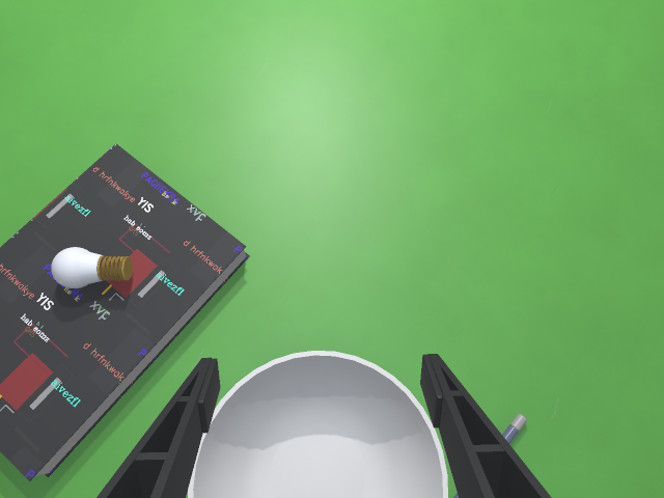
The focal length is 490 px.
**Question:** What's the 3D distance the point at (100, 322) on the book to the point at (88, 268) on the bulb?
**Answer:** 38 millimetres

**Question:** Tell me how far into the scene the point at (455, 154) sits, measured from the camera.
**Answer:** 404 millimetres

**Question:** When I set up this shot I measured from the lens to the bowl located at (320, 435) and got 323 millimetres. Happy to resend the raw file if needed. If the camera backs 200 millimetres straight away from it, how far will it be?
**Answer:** 523 millimetres

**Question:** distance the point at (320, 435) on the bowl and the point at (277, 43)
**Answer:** 331 millimetres

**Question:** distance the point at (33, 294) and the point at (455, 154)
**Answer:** 333 millimetres

